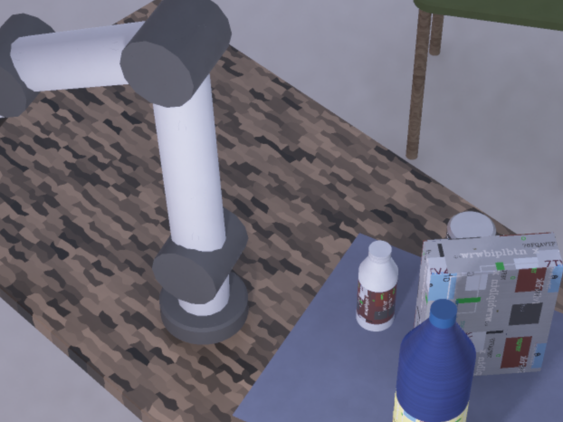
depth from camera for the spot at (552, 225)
About 3.12 m from the camera.
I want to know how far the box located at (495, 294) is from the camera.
The camera is 1.75 m from the box located at (495, 294).
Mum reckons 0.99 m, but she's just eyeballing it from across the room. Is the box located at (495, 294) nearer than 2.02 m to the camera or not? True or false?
true
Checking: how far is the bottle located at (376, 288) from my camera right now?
Maybe 1.86 m.
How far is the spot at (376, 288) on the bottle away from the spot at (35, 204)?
About 0.56 m.
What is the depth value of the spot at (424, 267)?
1.75 m, roughly.
